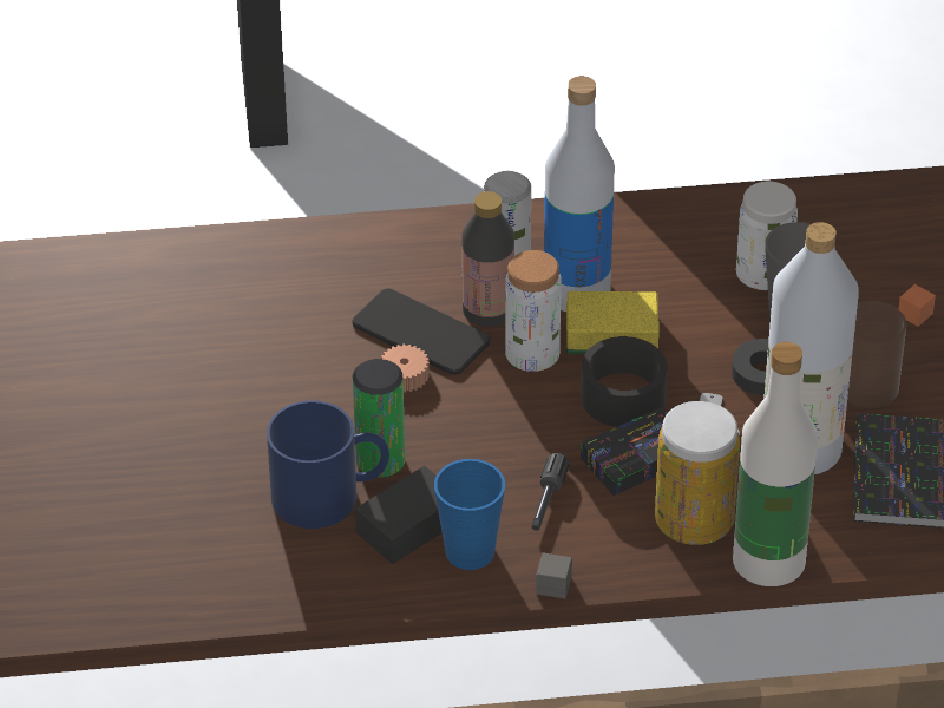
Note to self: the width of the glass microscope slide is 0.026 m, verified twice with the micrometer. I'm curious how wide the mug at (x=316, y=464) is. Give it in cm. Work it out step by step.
Depth ≈ 344.0 cm
Edges: (268, 427), (356, 497)
Apparent size = √((356 - 268)² + (497 - 427)²) = 112 px
Focal length ≈ 3270 px
Actual size = depth × apparent size / focal length = 344.0 × 112 / 3270 = 11.8 cm
